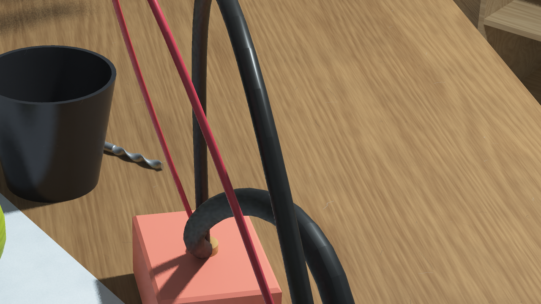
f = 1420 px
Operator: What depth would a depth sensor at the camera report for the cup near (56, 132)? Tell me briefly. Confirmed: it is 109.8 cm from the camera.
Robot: That's 109.8 cm.
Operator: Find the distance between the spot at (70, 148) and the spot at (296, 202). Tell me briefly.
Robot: Straight line: 18.9 cm.
